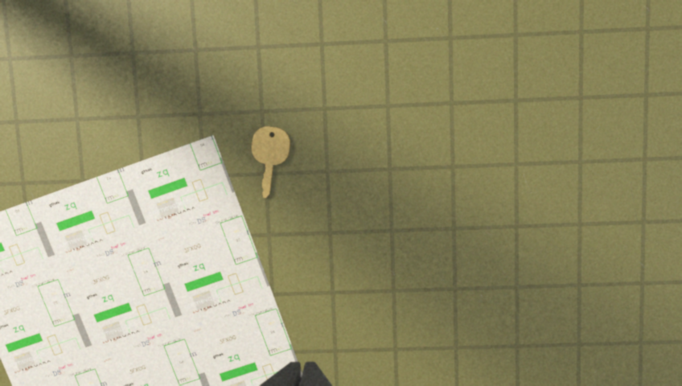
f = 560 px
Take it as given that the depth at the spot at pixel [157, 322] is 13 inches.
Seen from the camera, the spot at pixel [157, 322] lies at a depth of 13 inches.
